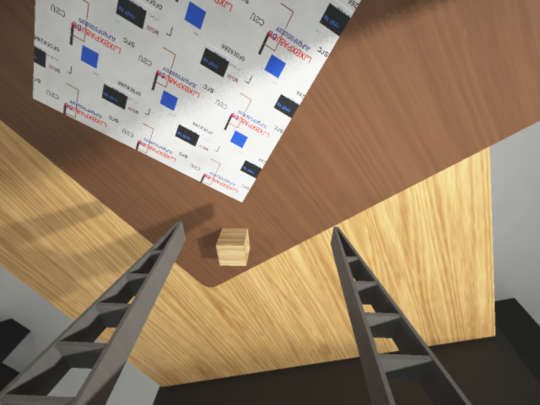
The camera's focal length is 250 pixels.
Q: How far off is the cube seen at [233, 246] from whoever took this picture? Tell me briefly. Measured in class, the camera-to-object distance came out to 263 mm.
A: The range from the camera to the cube seen at [233, 246] is 263 mm.
